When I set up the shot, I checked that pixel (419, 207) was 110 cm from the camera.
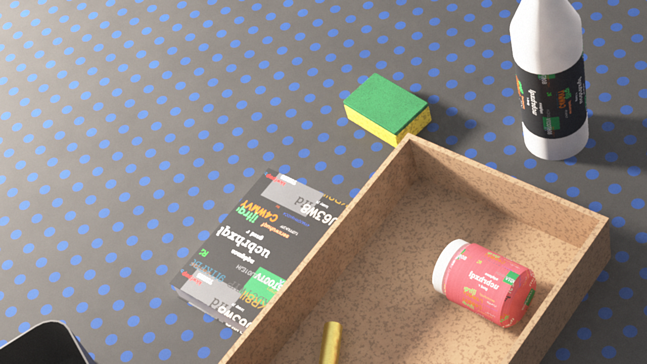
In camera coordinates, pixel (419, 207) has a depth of 110 cm.
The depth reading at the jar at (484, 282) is 97 cm.
